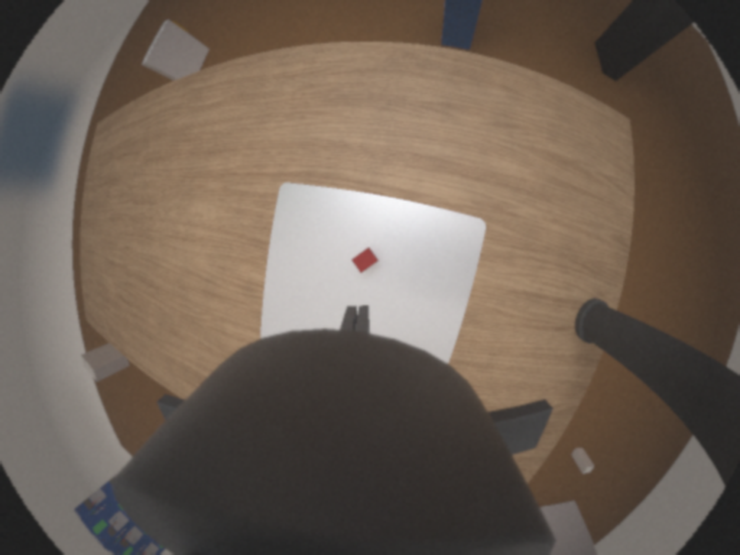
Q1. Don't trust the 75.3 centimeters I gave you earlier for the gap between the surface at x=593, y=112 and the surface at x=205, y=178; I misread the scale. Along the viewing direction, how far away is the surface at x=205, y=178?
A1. 46.4 centimeters

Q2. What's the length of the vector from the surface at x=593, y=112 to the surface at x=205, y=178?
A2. 85.5 centimeters

